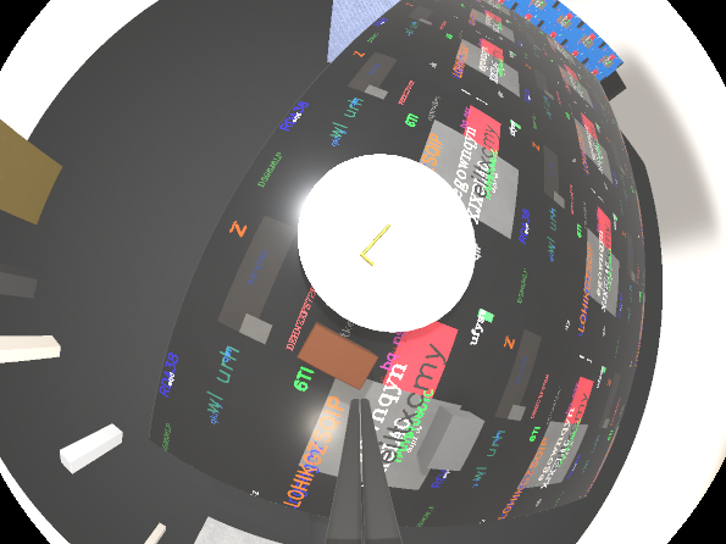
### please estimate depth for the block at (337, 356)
~22.6 centimetres

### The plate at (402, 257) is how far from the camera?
~29.7 centimetres

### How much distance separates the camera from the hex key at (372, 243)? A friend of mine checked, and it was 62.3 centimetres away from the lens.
62.3 centimetres

